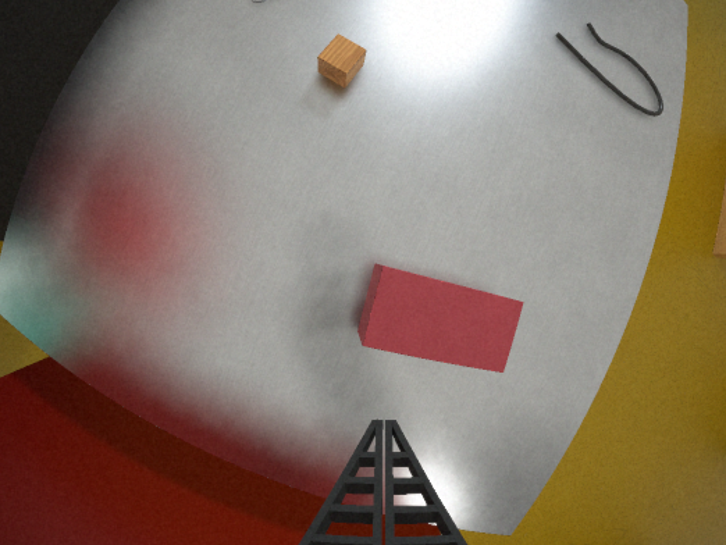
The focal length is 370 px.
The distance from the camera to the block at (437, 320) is 273 mm.
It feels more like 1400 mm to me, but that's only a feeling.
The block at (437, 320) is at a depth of 273 mm.
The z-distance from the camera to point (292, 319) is 313 mm.
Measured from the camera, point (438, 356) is 275 mm away.
